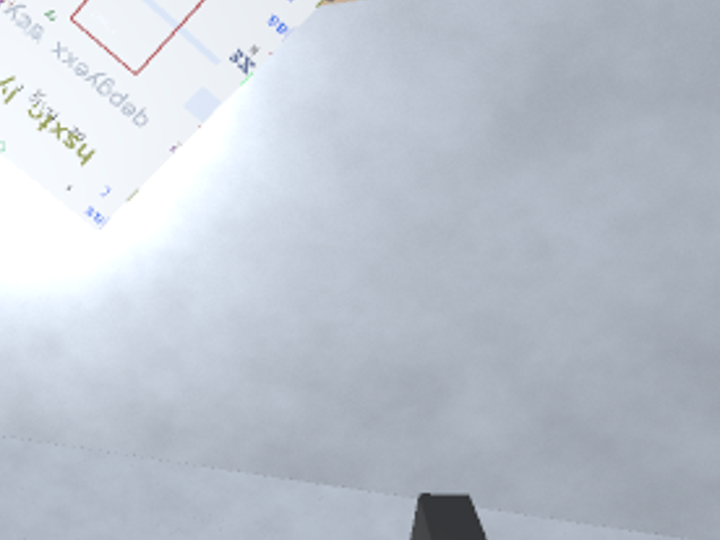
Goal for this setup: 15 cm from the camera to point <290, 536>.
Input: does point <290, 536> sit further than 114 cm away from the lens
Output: Yep
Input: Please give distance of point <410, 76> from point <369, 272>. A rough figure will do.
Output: They're about 10 cm apart.
